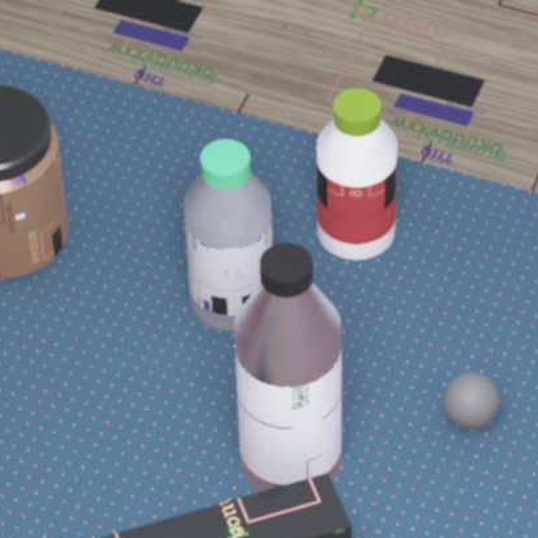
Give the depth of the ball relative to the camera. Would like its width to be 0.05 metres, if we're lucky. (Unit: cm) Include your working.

Physical size ≈ 3.4 cm
Endpoints: (443, 401), (499, 401)
Size in pixels = 499 - 443 = 56 px
Focal length ≈ 2590 px
Depth = focal length · physical size / size in pixels = 2590 · 3.4 / 56 = 157.2 cm
